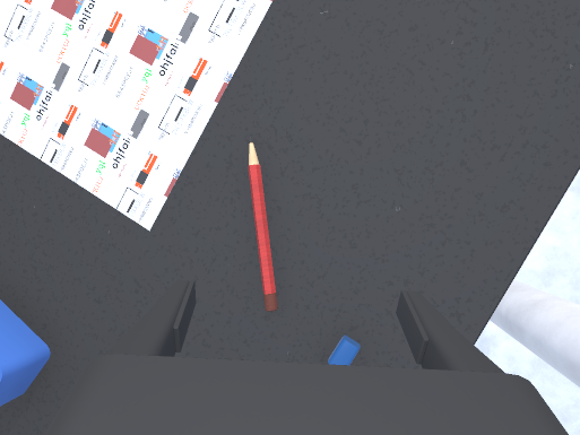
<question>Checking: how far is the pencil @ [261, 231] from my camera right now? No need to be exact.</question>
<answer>around 30 centimetres</answer>
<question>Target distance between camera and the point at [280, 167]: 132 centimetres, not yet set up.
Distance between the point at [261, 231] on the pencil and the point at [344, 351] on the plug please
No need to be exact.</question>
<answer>around 11 centimetres</answer>
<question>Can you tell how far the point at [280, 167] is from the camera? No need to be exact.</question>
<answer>around 31 centimetres</answer>
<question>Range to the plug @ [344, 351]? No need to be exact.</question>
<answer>around 29 centimetres</answer>
